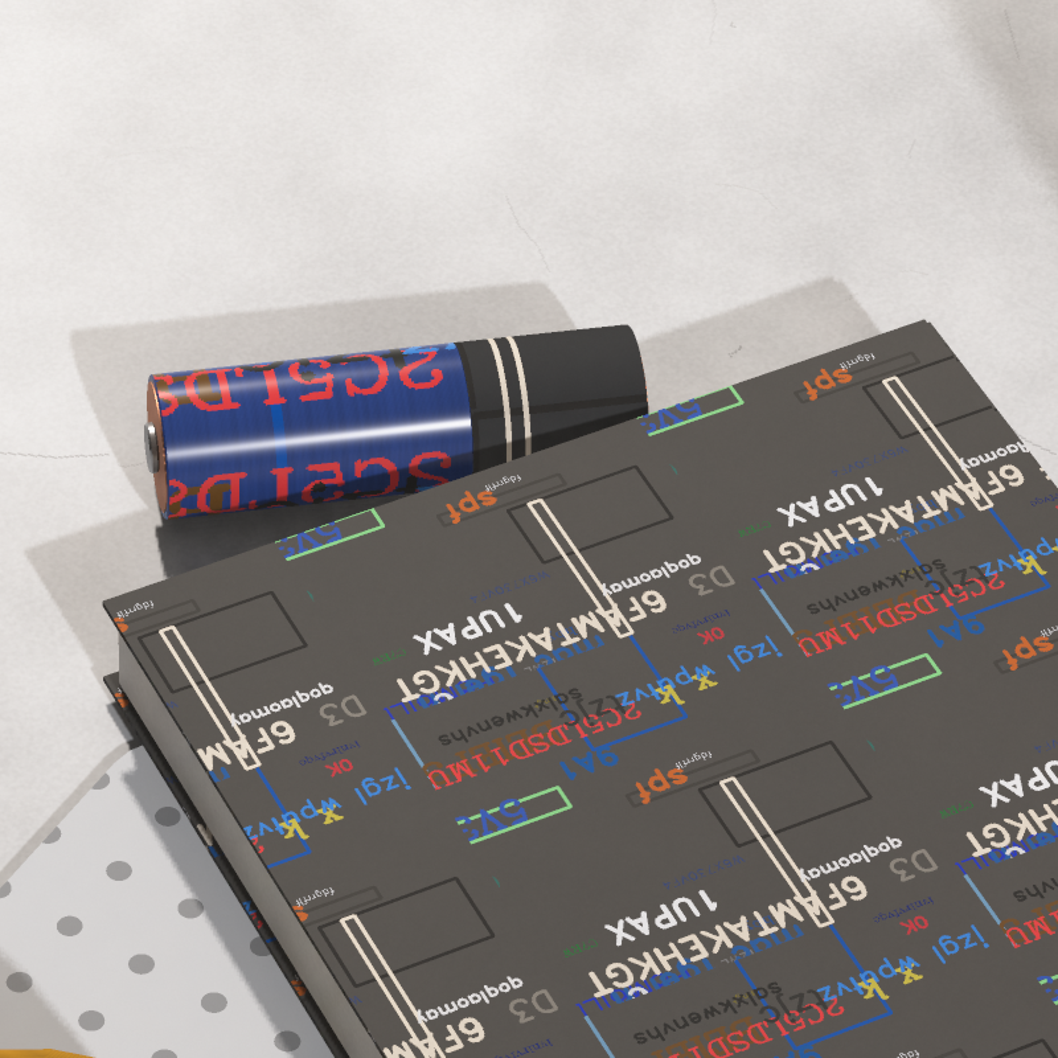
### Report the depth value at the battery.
Around 0.93 m.

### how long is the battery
Around 0.072 m.

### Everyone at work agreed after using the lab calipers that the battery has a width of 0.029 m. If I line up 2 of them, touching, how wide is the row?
0.058 m.

